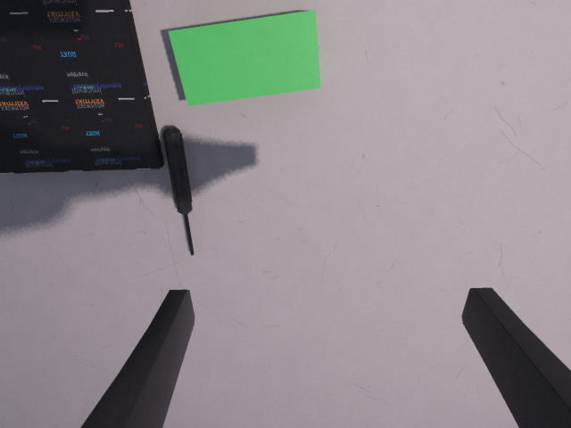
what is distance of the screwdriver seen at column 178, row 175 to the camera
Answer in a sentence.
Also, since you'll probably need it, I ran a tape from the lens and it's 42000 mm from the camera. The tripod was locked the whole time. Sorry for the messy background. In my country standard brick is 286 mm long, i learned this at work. Roughly 258 mm. The 42000 mm figure must have the wrong number or unit.
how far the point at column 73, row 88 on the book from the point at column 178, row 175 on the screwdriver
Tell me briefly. ~87 mm
